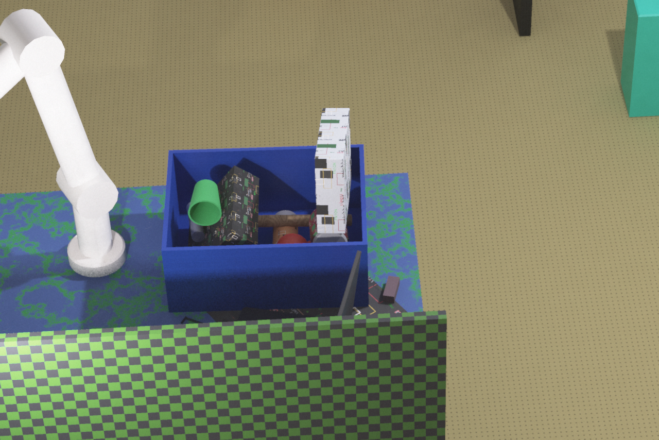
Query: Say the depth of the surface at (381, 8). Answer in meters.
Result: 5.8
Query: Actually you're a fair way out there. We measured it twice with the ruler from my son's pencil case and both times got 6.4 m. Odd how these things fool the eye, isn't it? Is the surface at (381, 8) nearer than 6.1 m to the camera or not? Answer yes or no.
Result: no
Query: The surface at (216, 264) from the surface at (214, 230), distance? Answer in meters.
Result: 0.1
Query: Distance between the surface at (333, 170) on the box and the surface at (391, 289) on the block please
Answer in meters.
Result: 0.3
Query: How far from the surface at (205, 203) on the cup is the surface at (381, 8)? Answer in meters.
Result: 2.1
